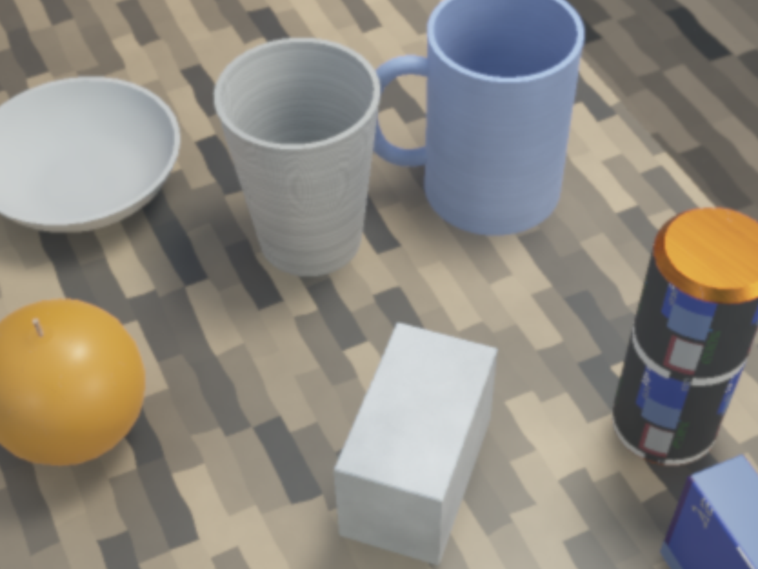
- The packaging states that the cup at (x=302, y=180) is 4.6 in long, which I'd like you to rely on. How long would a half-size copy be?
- 2.3 in.
